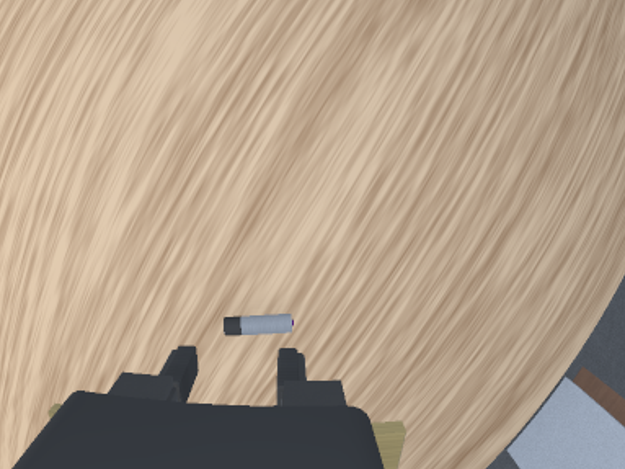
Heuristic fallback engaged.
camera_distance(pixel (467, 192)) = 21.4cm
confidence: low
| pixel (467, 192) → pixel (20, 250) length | 36.6cm. |
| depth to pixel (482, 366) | 30.9cm. |
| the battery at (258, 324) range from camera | 27cm. |
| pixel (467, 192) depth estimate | 27.8cm. |
